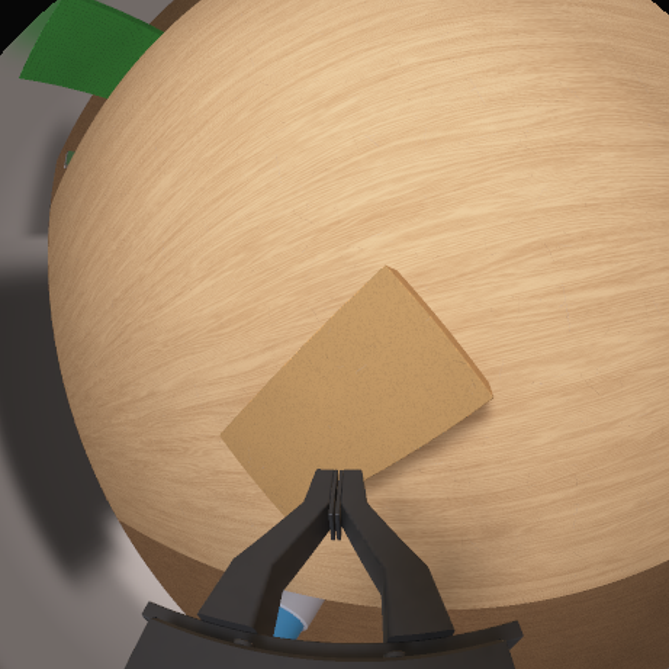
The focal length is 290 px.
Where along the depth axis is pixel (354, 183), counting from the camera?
200 mm.
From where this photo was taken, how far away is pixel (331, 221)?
211 mm.
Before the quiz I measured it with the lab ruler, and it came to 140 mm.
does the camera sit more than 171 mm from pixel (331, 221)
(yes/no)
No.
